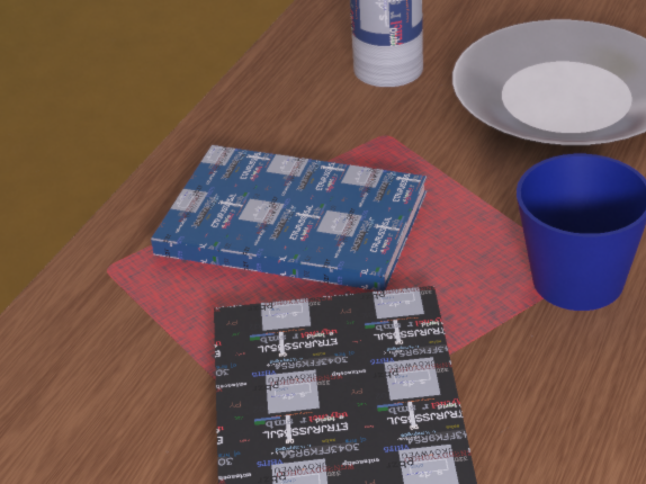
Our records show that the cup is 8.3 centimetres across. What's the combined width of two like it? 16.6 centimetres
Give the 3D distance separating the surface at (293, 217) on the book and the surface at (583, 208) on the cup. about 21.2 centimetres
